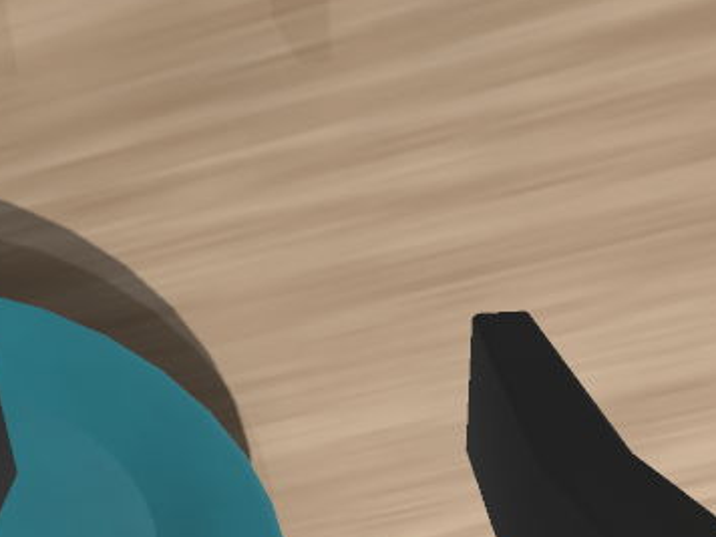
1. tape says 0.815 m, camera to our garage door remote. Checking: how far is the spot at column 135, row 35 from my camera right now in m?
0.203 m
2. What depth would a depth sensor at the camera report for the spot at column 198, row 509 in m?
0.246 m
